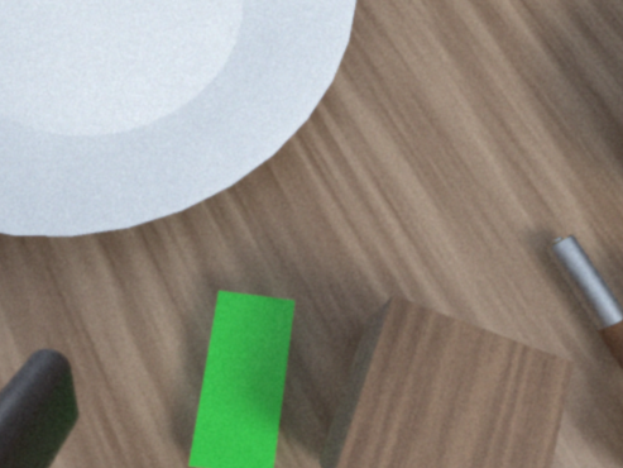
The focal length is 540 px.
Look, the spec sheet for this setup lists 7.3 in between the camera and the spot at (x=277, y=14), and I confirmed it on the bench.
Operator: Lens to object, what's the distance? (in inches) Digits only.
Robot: 7.3
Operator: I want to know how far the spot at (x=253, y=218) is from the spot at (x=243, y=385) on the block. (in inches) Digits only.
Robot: 2.1
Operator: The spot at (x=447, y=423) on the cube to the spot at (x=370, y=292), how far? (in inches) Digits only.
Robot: 2.2
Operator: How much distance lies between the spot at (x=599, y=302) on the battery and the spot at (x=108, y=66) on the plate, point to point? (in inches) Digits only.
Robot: 6.8
